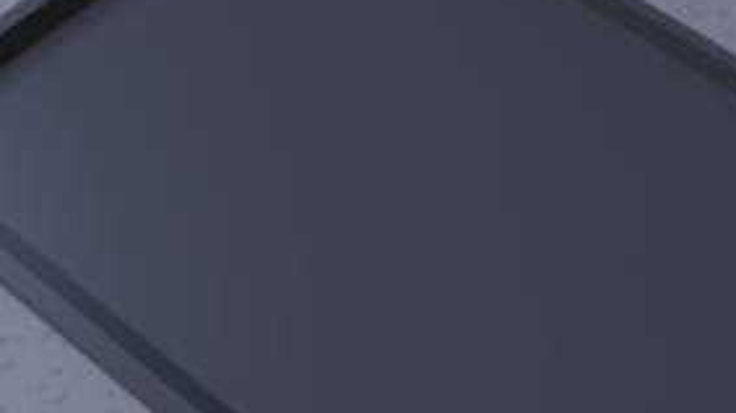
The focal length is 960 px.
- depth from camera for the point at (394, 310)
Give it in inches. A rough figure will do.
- 11in
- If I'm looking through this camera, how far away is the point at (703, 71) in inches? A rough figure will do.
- 13in
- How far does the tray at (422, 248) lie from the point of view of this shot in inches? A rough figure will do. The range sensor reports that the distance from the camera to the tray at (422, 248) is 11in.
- 11in
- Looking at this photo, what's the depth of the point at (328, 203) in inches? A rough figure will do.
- 11in
